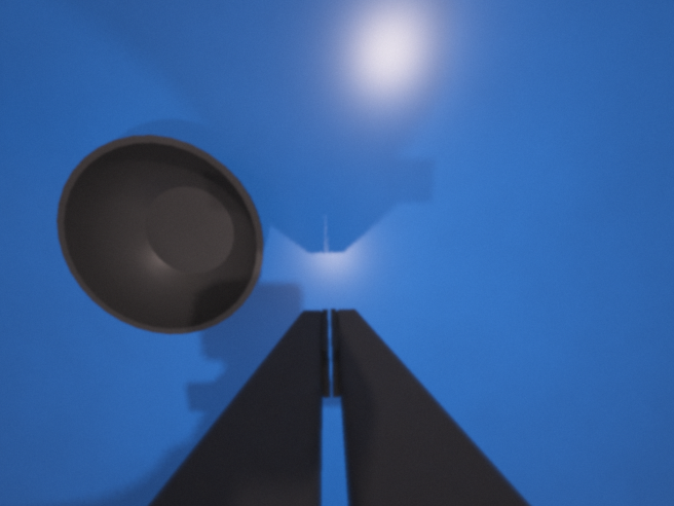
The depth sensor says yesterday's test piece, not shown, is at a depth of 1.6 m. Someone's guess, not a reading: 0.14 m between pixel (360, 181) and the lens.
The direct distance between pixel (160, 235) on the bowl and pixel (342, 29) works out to 0.137 m.
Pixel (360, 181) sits 0.167 m from the camera.
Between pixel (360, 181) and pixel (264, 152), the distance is 0.052 m.
